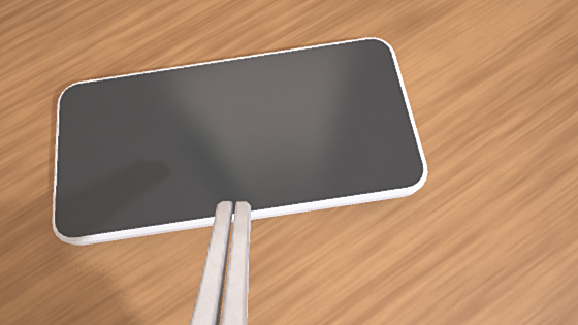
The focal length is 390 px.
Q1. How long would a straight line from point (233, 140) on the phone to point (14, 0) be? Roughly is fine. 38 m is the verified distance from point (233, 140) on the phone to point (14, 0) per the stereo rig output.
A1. I think there's been a mix-up: it looks like 0.14 m, not 38 m.

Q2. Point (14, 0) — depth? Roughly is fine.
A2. approx. 0.19 m

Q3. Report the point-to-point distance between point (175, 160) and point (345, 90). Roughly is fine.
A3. approx. 0.08 m

